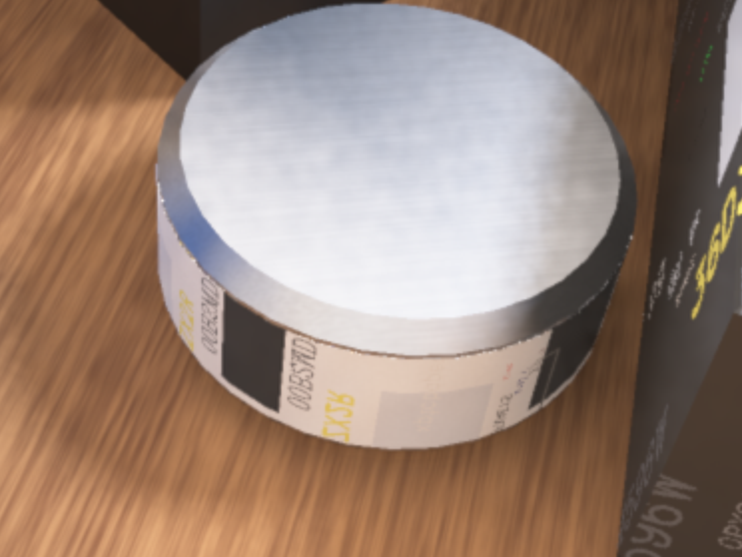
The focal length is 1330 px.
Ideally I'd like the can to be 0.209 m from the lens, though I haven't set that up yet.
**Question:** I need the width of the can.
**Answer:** Approximately 0.081 m

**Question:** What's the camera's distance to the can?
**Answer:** Approximately 0.219 m

